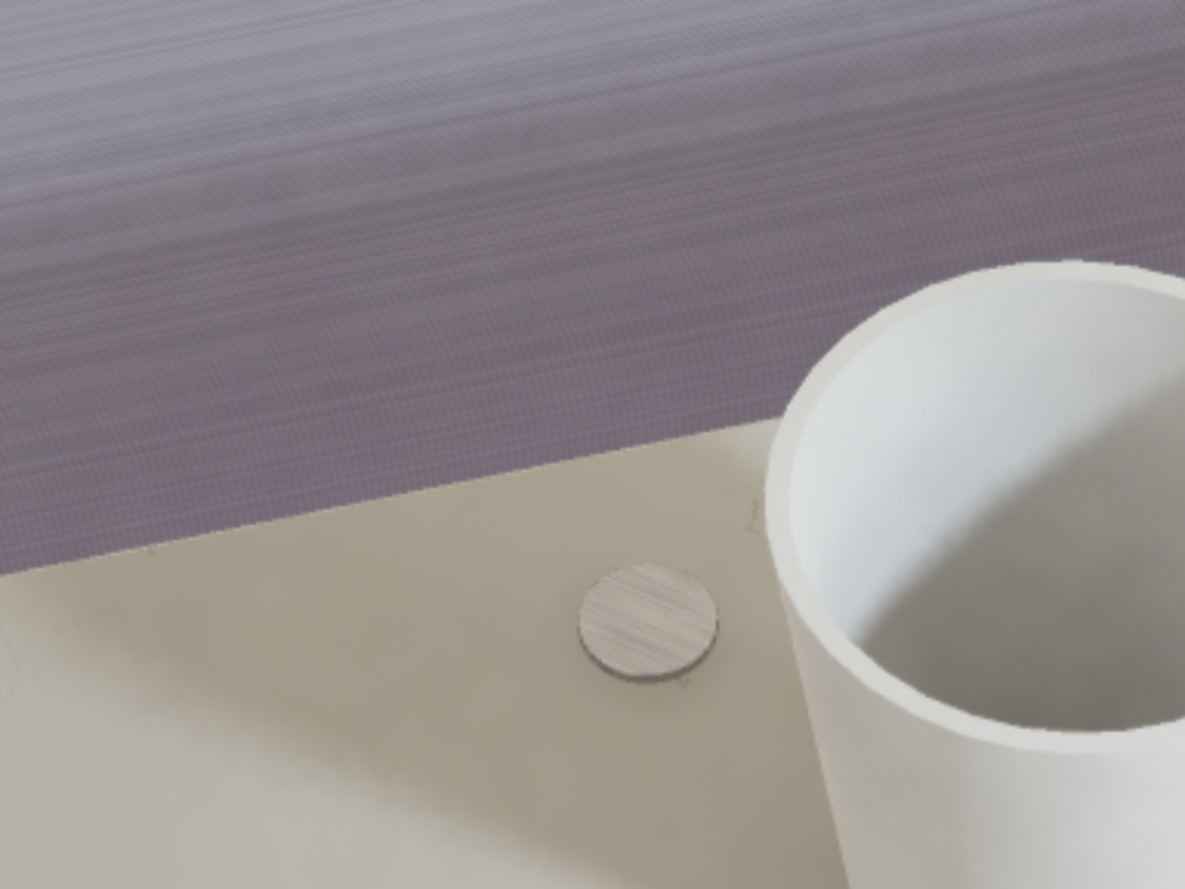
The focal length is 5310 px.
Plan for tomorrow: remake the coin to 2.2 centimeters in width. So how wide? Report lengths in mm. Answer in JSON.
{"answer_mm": 19}
